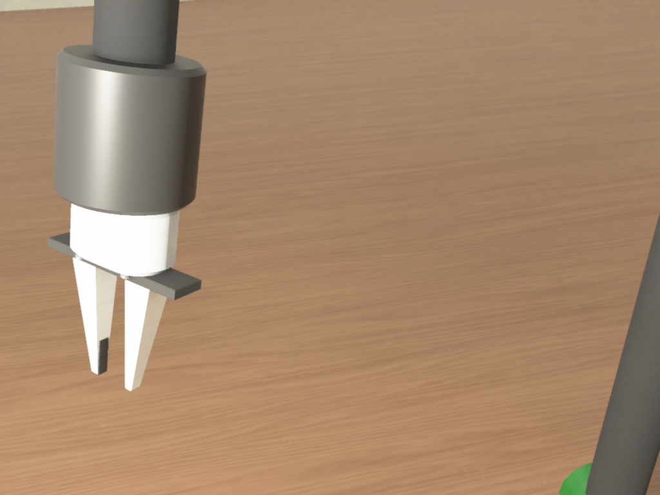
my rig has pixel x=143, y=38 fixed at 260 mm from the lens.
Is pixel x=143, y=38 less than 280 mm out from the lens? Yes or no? Yes.
